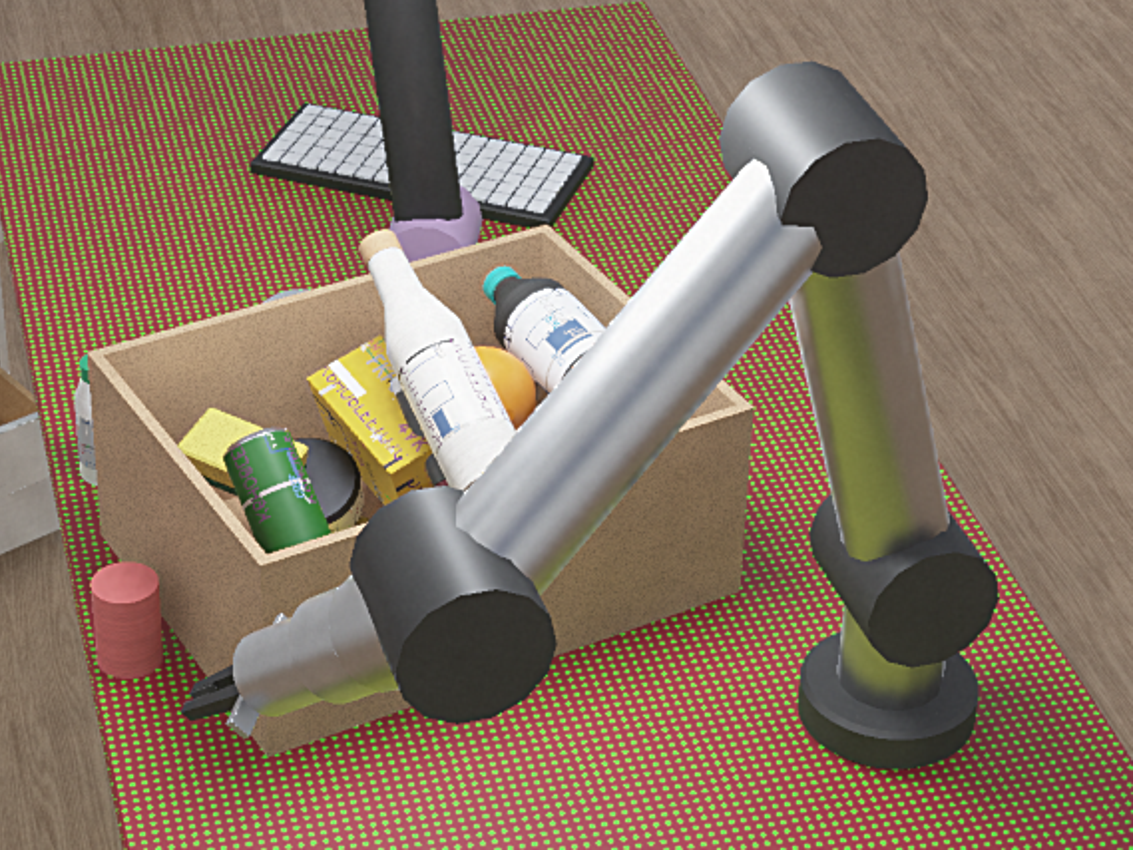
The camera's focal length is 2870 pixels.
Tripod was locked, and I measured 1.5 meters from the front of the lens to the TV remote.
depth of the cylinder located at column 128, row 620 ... 2.07 meters
